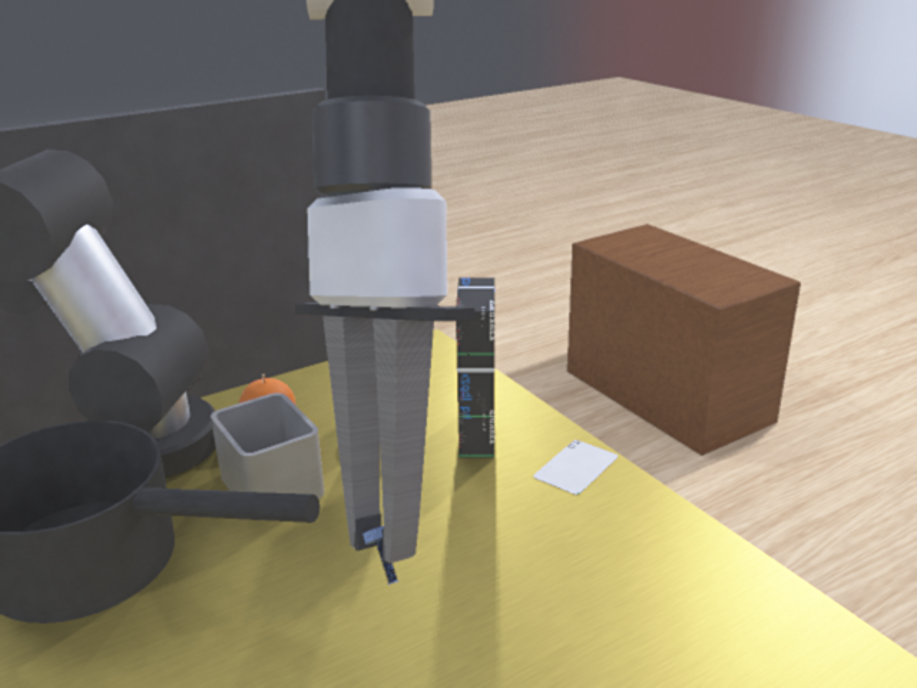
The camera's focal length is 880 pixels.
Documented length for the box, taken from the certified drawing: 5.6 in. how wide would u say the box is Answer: roughly 1.1 in
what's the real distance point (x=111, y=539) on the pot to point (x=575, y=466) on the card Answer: roughly 13.4 in
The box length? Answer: 5.6 in
